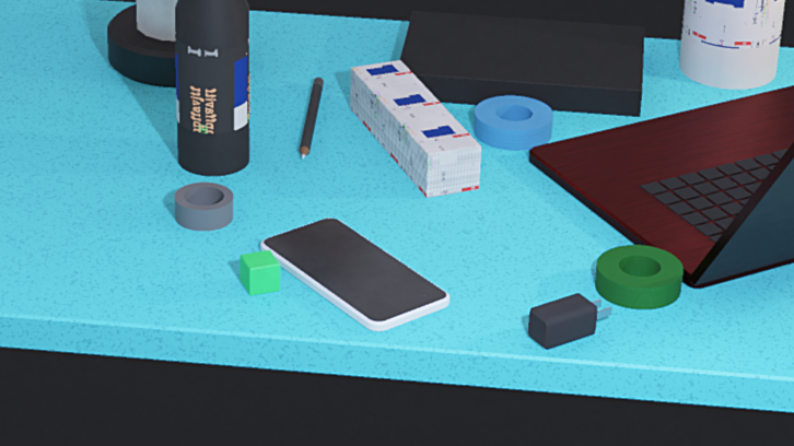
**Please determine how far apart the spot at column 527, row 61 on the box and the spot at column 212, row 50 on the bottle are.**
0.33 m

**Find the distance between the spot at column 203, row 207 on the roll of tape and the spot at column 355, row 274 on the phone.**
0.15 m

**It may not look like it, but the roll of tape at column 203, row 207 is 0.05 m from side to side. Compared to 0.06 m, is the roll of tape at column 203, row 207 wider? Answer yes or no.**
no

